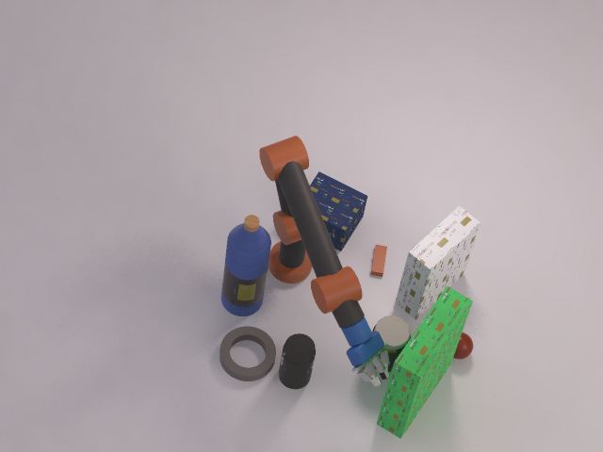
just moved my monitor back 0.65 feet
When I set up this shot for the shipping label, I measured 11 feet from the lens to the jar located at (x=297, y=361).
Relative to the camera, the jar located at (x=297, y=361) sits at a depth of 11 feet.
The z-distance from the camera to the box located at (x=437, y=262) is 11 feet.
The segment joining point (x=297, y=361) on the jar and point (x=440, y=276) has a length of 1 foot.
